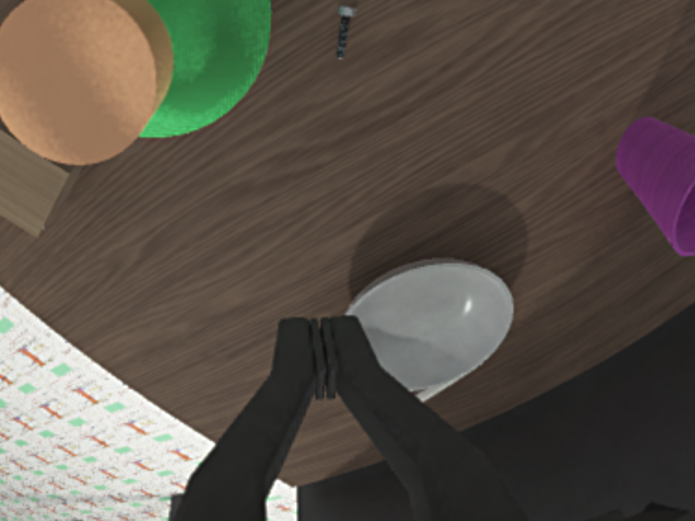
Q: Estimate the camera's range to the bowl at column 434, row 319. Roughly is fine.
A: roughly 35cm
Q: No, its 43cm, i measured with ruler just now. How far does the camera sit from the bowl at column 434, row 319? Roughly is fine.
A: 43cm
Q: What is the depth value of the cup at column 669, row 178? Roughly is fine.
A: roughly 27cm
